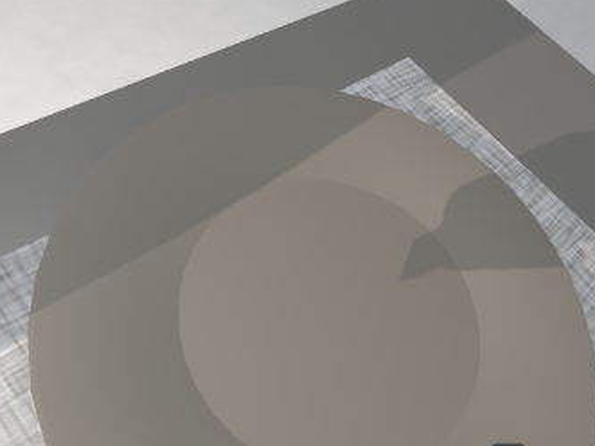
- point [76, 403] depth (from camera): 7.8 inches
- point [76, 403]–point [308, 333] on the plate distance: 3.9 inches
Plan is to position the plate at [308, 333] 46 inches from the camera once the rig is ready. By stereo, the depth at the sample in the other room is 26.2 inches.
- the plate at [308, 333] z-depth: 9.6 inches
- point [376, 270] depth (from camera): 10.7 inches
